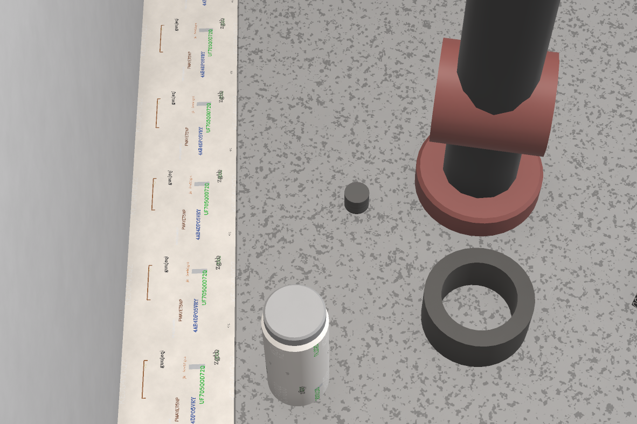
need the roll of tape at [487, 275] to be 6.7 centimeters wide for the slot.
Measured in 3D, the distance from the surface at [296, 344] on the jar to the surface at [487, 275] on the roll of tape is 25.9 centimeters.
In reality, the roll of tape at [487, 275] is 10.8 centimeters wide.
